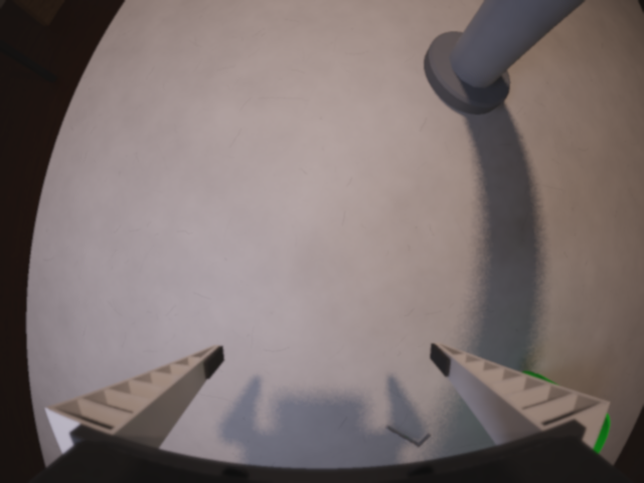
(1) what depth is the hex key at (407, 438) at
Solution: 24 centimeters
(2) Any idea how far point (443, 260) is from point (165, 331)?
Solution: 25.6 centimeters
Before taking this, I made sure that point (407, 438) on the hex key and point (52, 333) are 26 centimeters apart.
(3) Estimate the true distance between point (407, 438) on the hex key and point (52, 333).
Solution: 26 centimeters
